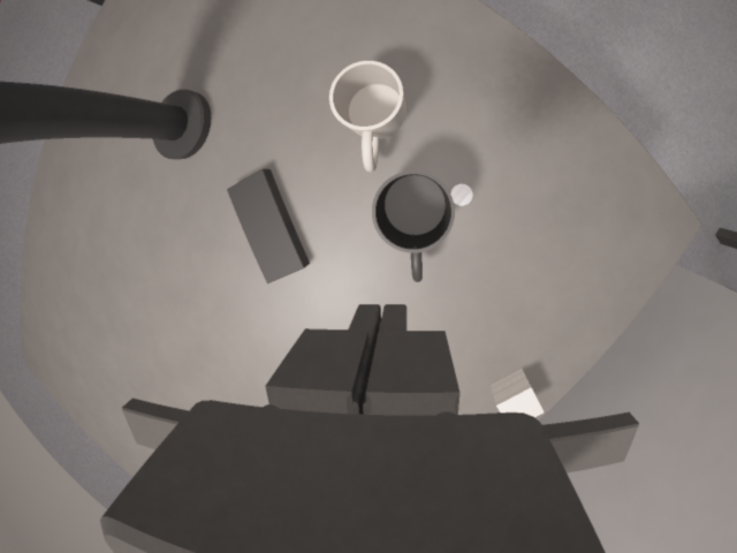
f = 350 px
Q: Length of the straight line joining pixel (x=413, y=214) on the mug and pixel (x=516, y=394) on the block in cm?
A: A string stretched from pixel (x=413, y=214) on the mug to pixel (x=516, y=394) on the block would measure 24.1 cm.
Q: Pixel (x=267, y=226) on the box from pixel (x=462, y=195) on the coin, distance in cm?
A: The distance from pixel (x=267, y=226) on the box to pixel (x=462, y=195) on the coin is 21.6 cm.
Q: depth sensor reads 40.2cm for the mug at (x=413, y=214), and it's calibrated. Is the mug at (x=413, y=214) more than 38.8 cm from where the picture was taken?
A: yep
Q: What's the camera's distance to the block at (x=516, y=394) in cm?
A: The distance between the lens and the block at (x=516, y=394) is 40 cm.
